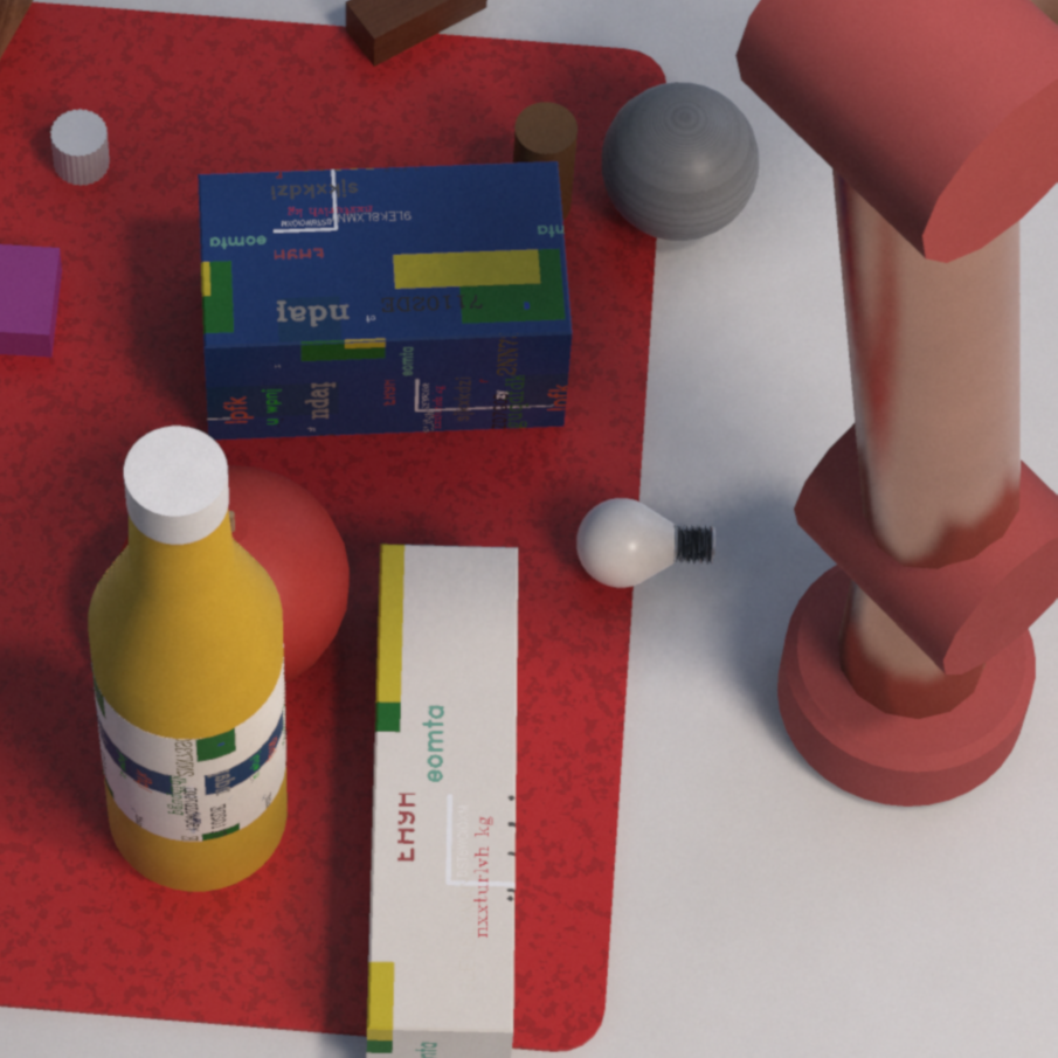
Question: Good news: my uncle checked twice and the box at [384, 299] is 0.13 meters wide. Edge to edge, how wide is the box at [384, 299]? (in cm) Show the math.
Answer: Physical span: about 13.0 cm (as stated)
Answer: 13.0 cm
